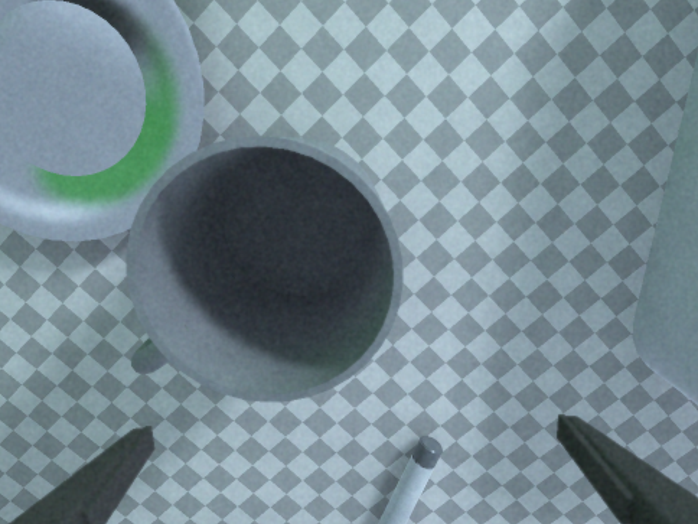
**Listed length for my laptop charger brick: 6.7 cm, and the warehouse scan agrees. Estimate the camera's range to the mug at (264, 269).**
That's 25.4 cm.

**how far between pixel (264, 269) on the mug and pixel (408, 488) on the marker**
The distance is about 15.9 cm.

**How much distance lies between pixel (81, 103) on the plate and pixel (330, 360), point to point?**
I get 18.4 cm.

